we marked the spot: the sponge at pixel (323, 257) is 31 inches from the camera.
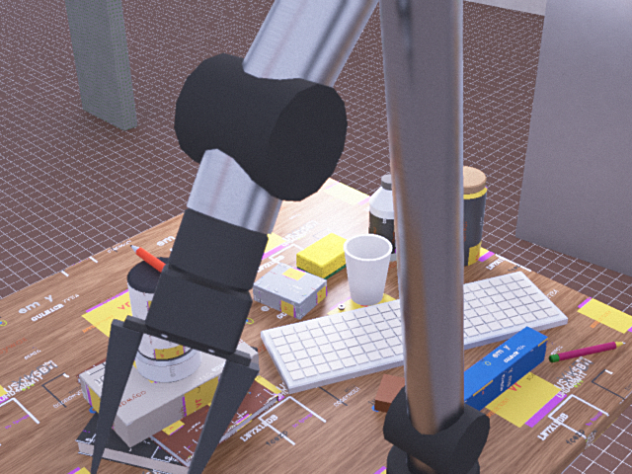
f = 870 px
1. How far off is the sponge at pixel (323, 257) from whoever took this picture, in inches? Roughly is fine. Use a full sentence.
The camera sees the sponge at pixel (323, 257) at a depth of 31 inches.
